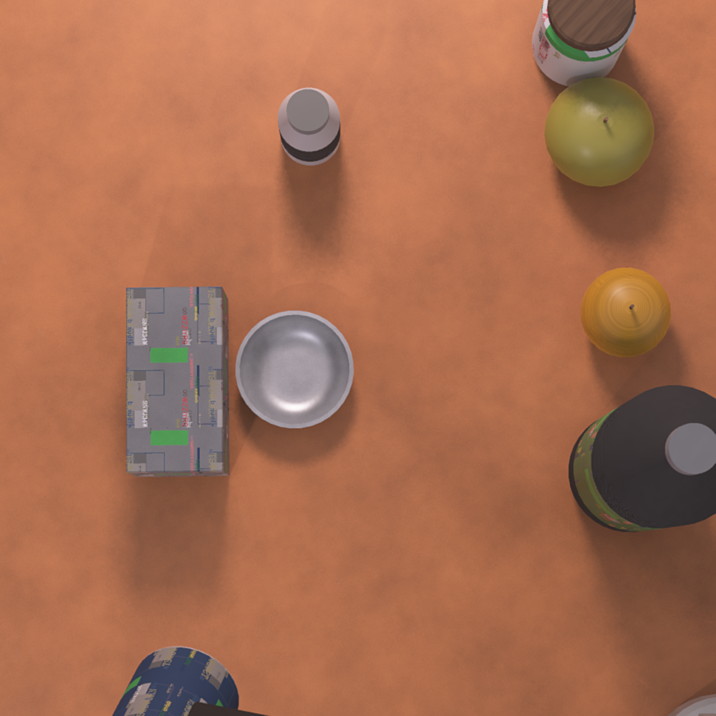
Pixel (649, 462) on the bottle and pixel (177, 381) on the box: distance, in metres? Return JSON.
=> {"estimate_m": 0.37}
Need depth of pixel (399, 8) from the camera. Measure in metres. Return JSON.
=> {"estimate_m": 1.61}
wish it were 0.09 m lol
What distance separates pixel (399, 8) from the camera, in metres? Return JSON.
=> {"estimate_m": 1.61}
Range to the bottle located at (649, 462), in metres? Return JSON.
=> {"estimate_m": 1.31}
